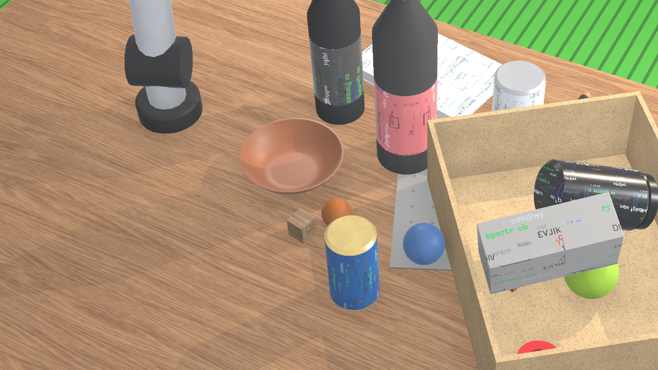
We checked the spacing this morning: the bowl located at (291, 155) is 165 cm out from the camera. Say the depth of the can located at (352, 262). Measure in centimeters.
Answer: 138 cm
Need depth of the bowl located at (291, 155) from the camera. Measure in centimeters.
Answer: 165 cm
